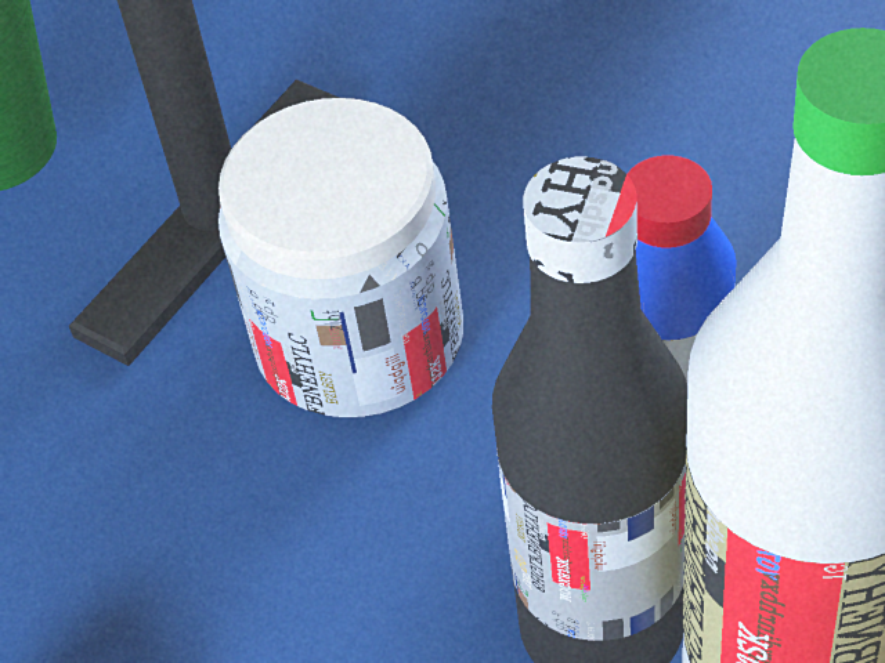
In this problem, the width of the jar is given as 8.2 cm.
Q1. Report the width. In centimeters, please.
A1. 8.2

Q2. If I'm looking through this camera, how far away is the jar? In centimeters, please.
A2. 66.8

